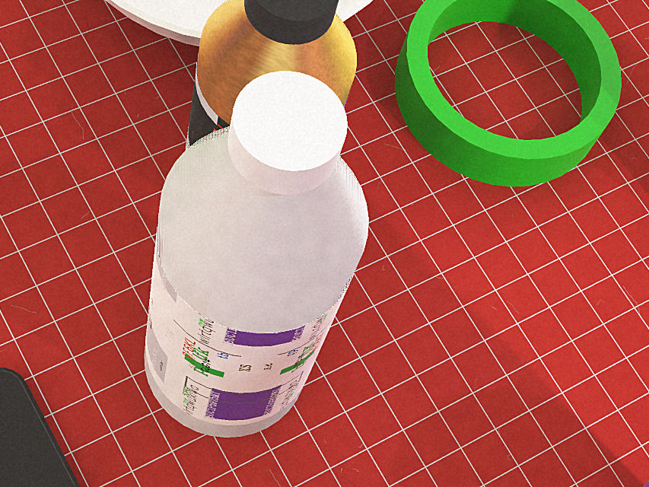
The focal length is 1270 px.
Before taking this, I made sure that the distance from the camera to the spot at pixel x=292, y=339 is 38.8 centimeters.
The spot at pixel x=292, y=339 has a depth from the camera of 38.8 centimeters.
